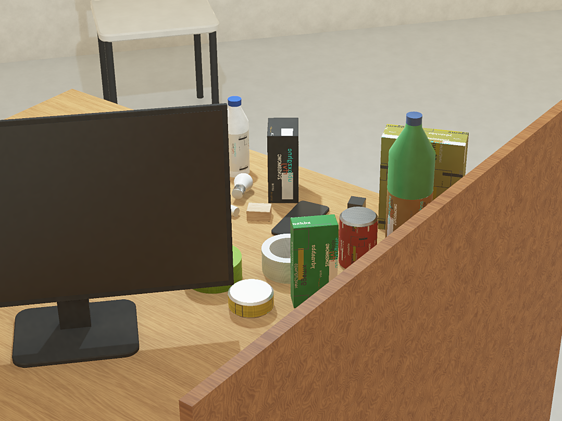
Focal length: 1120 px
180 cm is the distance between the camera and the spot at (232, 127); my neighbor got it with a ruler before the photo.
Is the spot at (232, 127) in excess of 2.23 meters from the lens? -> no
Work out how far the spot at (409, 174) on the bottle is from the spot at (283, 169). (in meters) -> about 0.27 meters
